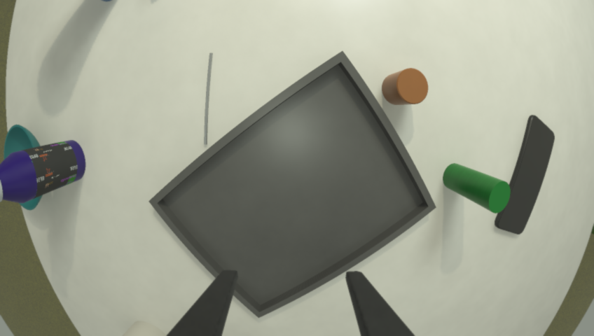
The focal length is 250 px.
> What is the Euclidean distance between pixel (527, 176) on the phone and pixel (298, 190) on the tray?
around 294 millimeters
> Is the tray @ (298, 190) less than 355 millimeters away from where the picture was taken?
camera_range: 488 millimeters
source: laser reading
no
